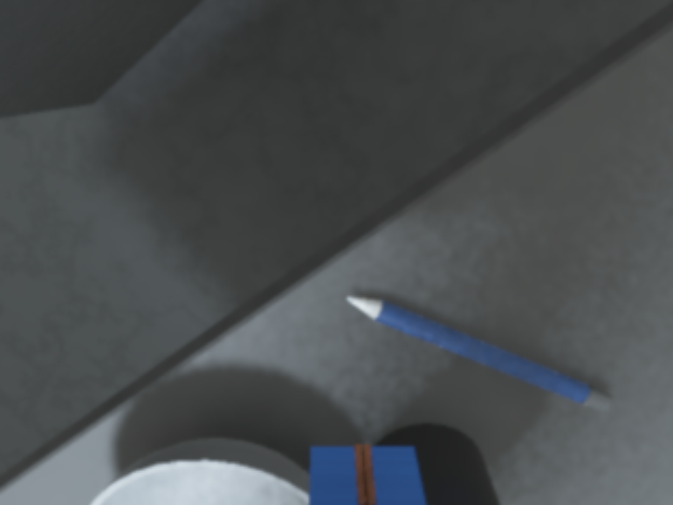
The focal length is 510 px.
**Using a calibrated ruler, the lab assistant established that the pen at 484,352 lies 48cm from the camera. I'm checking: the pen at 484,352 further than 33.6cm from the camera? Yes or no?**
yes

